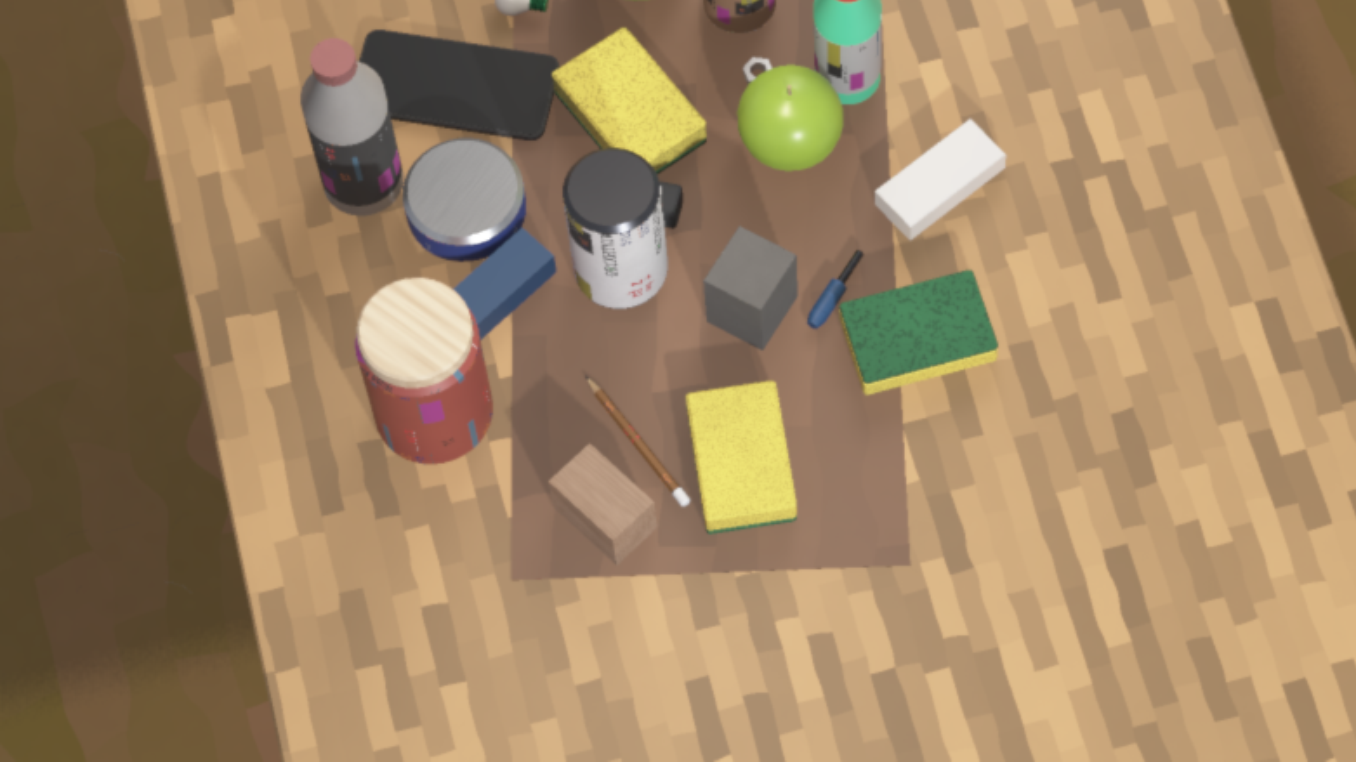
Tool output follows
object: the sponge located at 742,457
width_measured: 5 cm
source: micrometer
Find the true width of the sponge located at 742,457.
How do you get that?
Real size = 5.0 cm (as stated)
There's nothing to calculate: the width is 5.0 cm.
